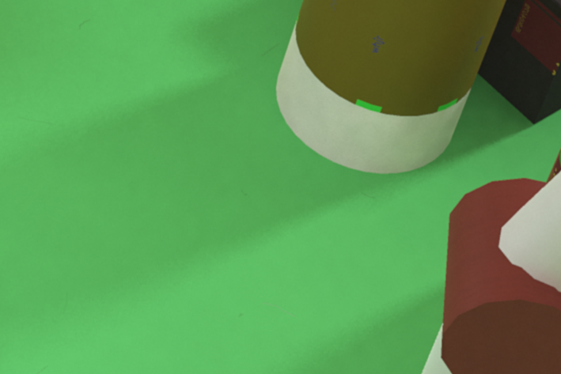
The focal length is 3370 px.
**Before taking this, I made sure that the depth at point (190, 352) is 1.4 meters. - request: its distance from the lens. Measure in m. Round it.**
1.4 meters

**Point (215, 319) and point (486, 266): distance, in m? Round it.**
about 0.2 meters

